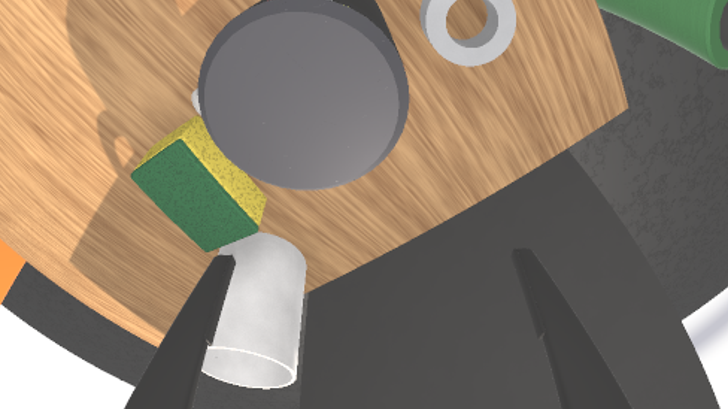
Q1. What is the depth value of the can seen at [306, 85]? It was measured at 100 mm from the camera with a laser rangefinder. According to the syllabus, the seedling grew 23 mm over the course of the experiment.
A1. 100 mm

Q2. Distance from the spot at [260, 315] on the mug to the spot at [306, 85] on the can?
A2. about 186 mm

